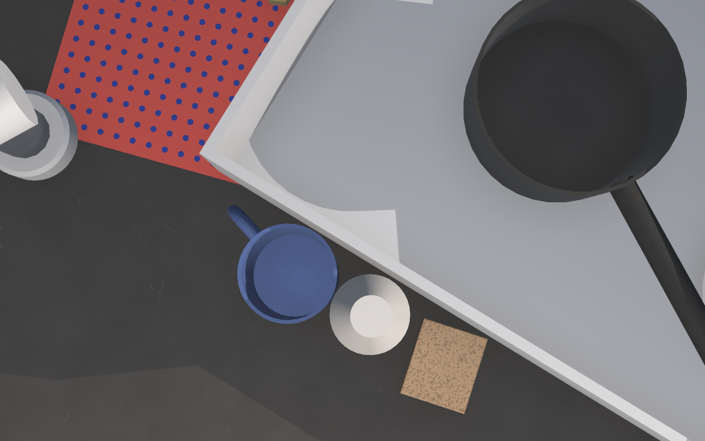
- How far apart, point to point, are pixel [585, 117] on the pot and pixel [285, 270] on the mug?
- 29.7 cm
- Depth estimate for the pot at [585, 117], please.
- 89.7 cm
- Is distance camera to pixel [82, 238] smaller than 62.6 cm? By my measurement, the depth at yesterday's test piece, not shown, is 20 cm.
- No
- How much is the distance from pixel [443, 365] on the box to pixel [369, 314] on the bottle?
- 17.2 cm
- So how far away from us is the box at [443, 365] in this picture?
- 86.8 cm
